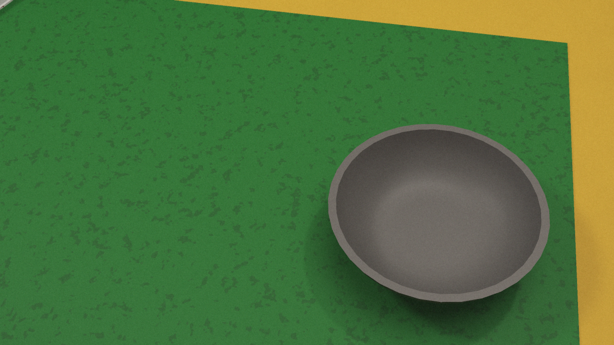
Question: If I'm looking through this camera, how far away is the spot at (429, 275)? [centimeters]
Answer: 26cm

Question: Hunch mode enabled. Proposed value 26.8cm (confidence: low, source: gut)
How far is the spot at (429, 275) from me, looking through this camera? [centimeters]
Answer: 26cm

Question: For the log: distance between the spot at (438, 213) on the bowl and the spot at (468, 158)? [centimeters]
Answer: 2.6cm

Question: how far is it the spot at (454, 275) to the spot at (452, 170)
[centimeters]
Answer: 4.8cm

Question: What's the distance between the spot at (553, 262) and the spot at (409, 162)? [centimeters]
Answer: 6.8cm

